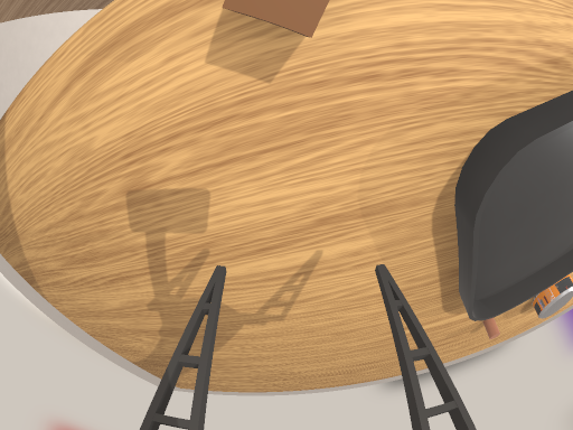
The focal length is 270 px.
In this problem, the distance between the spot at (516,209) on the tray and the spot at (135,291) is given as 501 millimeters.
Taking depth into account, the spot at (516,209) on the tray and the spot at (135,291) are 501 millimeters apart.
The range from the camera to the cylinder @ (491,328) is 378 millimeters.
